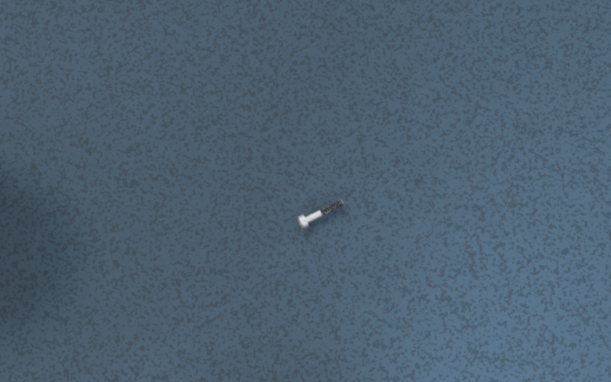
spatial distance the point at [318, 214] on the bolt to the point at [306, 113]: 0.06 metres
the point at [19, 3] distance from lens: 1.3 metres
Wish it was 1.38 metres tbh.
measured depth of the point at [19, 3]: 1.3 metres
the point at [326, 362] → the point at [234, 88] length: 0.16 metres
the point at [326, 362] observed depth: 1.21 metres
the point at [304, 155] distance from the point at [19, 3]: 0.18 metres
